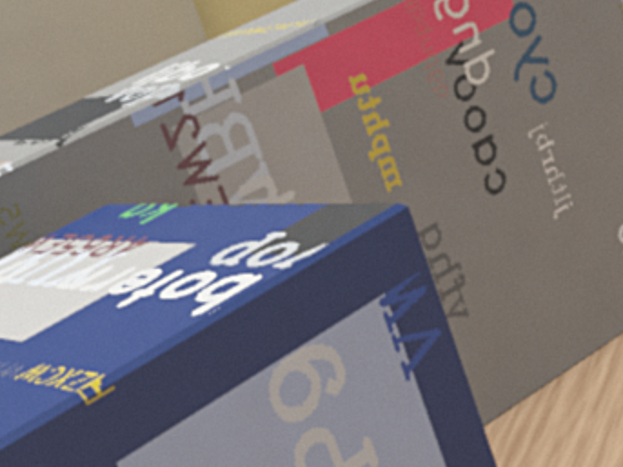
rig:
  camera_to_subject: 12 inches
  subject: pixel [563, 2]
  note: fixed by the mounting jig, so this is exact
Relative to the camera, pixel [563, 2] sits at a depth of 12 inches.
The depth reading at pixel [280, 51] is 11 inches.
